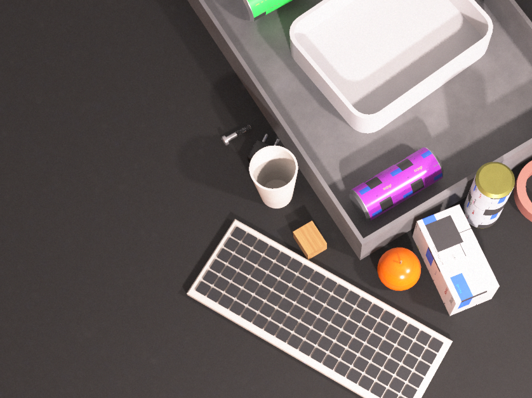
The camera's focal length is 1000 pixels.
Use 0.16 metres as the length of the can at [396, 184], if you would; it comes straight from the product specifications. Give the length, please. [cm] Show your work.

Real size = 16.0 cm, as given
There's nothing to calculate: the length is 16.0 cm.
